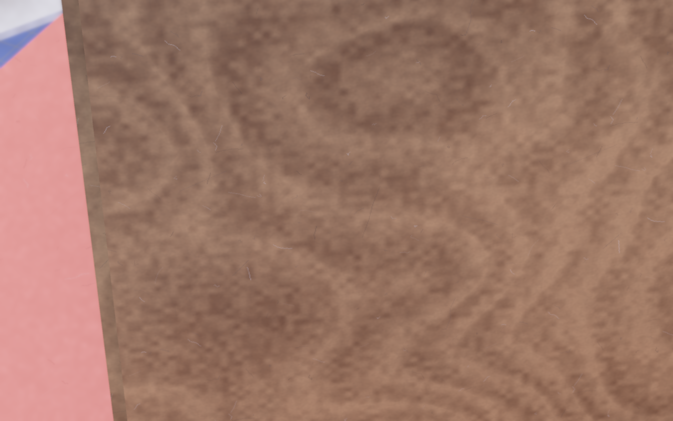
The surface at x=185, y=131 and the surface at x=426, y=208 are 5.4cm apart.
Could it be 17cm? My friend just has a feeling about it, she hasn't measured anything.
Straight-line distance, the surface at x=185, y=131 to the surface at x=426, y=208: 5.4cm.
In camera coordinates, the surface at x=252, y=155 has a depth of 33.4cm.
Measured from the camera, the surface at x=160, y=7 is 30.9cm away.
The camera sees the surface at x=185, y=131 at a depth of 32.9cm.
